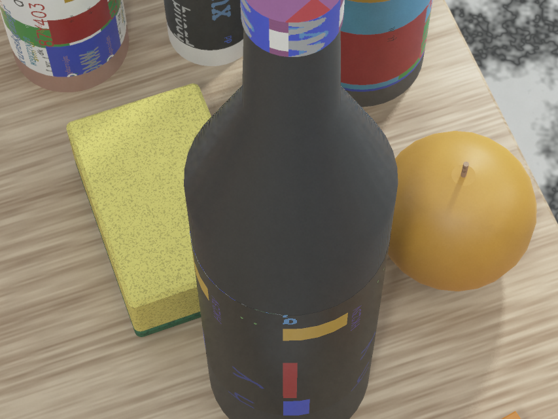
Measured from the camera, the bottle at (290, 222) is 465 millimeters away.
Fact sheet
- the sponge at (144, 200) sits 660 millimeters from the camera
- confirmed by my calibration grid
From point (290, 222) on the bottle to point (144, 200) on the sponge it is 206 millimeters.
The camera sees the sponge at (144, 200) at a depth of 660 millimeters.
